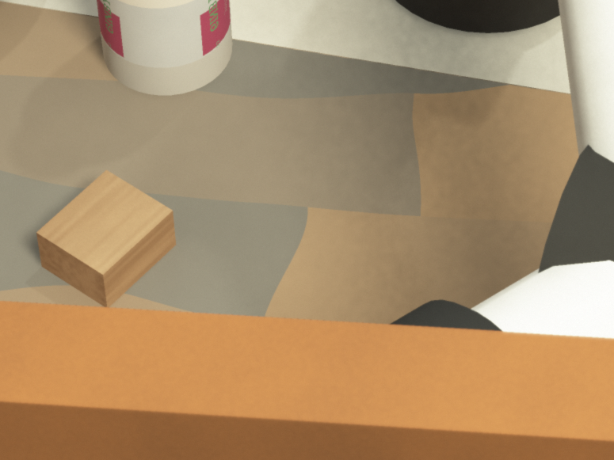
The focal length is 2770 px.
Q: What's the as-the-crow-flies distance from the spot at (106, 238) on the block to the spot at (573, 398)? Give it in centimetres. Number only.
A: 54.6
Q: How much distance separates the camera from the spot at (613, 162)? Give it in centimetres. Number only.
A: 76.2
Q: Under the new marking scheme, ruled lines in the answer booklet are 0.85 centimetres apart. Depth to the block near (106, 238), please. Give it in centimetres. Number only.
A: 96.3
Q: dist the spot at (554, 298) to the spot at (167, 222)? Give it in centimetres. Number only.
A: 26.2
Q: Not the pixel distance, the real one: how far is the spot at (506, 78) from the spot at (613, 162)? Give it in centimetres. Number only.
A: 27.4
